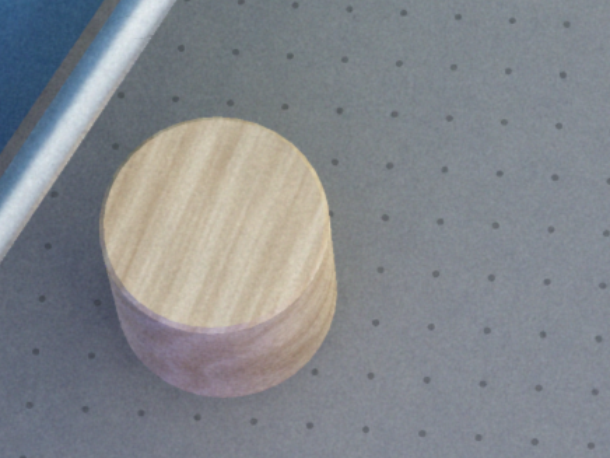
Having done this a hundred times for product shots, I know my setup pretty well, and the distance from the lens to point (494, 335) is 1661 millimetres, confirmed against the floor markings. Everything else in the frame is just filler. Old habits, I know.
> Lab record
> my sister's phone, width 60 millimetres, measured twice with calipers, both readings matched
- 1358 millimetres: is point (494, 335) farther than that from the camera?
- yes
